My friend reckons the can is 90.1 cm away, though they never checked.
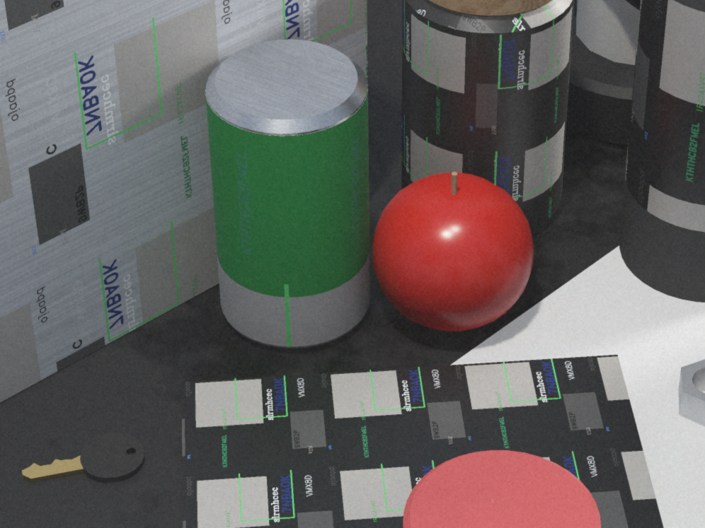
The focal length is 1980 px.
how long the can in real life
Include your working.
Depth ≈ 83.8 cm
Endpoints: (286, 39), (290, 348)
Size in the image = √((290 − 286)² + (348 − 39)²) = 309 px
Actual size = depth × size in the image / focal length = 83.8 × 309 / 1980 = 13.1 cm
